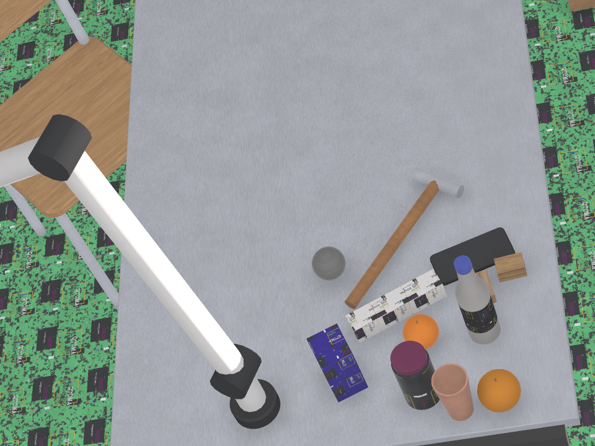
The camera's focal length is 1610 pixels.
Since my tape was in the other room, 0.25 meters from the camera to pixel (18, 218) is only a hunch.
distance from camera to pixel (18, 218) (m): 4.6
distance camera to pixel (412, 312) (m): 3.05
